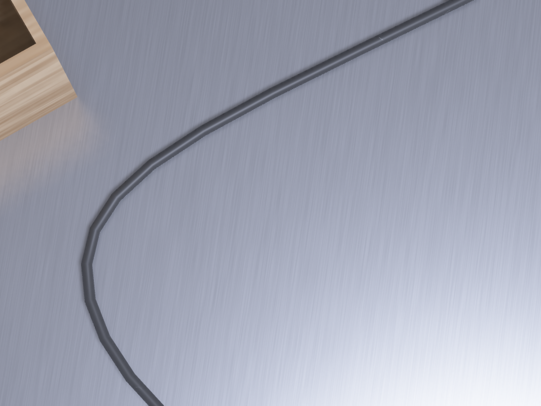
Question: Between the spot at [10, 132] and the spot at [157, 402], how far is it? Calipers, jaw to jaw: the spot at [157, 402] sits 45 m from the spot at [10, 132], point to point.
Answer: Roughly 0.149 m. The 45 m figure must have the wrong number or unit.

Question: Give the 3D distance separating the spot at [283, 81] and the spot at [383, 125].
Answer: 0.053 m.

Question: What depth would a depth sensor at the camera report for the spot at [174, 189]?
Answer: 0.769 m.

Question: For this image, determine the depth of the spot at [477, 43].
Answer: 0.781 m.

